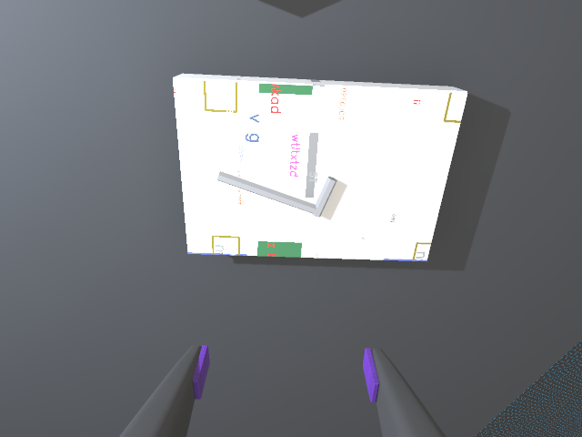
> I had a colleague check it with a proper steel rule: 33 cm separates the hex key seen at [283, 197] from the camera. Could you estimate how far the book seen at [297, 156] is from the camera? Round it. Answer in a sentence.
It's 32 cm away.
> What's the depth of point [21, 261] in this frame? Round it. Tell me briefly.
40 cm.
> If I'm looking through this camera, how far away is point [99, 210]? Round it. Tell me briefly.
38 cm from the camera.
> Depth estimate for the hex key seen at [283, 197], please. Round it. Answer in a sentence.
I'll go with the given 33 cm.
